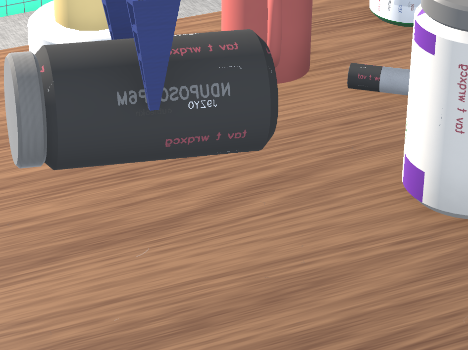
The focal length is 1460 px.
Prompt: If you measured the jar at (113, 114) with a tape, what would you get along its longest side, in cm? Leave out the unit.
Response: 14.5

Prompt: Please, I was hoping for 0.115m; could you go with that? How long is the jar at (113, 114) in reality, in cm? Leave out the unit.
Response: 14.5

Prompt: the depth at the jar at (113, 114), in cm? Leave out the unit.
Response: 75.3

